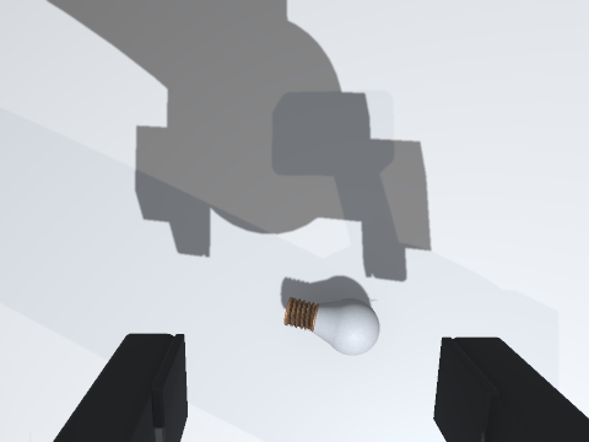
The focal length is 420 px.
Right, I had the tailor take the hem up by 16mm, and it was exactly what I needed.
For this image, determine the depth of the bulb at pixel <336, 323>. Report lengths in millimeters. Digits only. 156
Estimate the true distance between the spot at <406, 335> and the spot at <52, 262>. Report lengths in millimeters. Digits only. 169
